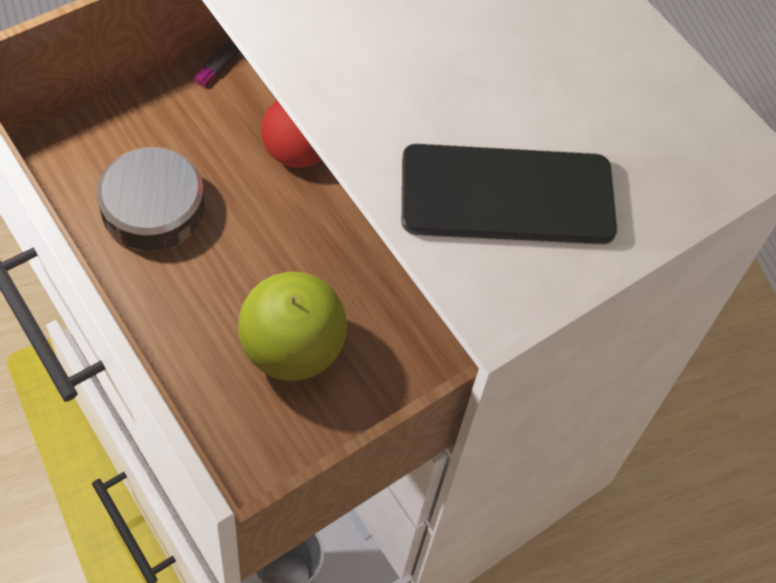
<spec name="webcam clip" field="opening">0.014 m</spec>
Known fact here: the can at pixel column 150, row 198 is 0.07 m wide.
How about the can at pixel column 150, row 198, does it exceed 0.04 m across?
yes
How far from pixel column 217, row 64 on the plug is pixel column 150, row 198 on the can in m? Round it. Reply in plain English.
Taking depth into account, pixel column 150, row 198 on the can and pixel column 217, row 64 on the plug are 0.14 m apart.
